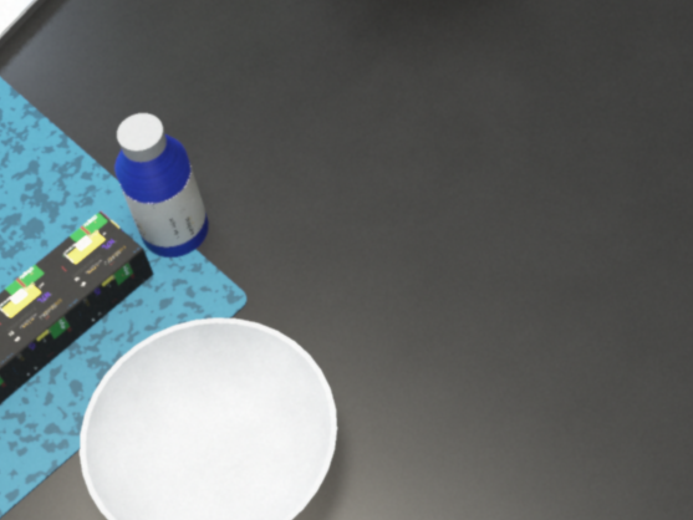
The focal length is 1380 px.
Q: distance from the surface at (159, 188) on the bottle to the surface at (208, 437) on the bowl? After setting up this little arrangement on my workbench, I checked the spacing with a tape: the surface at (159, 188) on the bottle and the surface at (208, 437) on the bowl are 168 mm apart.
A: 168 mm.
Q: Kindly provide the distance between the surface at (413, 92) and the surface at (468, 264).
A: 159 mm.
